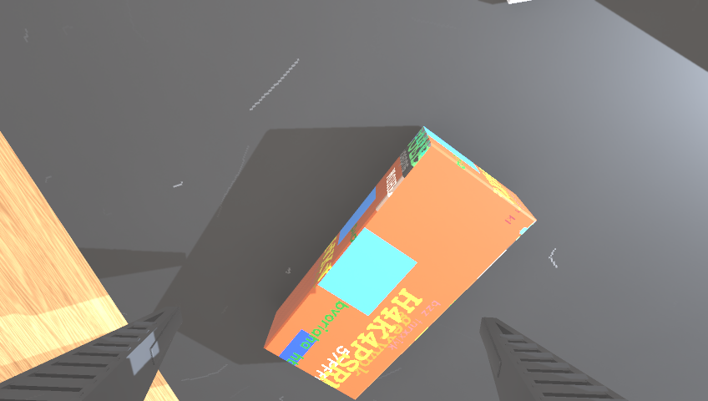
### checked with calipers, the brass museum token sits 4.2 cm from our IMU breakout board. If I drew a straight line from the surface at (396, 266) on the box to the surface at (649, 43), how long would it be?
12.8 cm

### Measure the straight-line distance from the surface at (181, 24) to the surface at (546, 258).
18.8 cm

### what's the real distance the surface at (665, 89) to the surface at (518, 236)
8.1 cm

